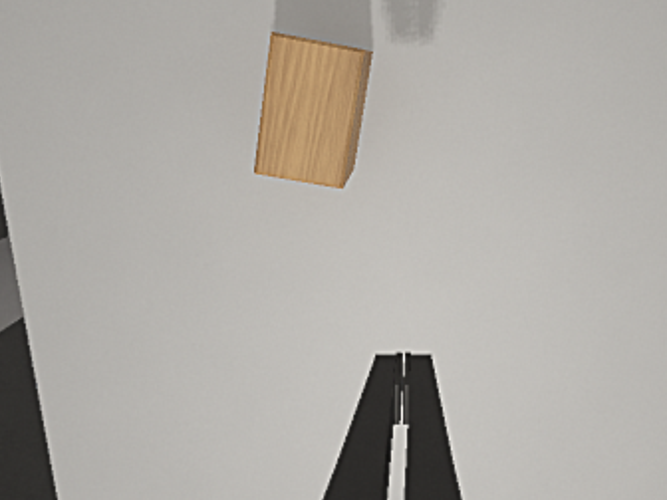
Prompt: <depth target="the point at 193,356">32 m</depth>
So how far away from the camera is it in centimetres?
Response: Roughly 32.4 cm. The 32 m figure must have the wrong number or unit.

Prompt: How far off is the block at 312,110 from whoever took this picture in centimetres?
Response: 22.3 cm

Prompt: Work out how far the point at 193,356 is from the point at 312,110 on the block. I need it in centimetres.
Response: 16.2 cm

